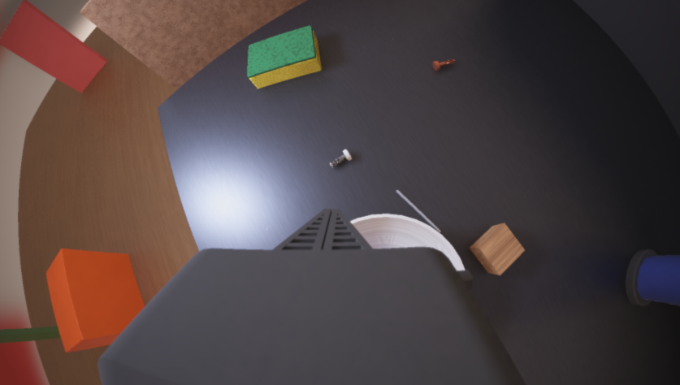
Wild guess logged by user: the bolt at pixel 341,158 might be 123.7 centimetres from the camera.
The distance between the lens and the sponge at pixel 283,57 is 37.8 centimetres.
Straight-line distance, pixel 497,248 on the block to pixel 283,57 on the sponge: 38.9 centimetres.
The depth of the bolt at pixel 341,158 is 35.6 centimetres.
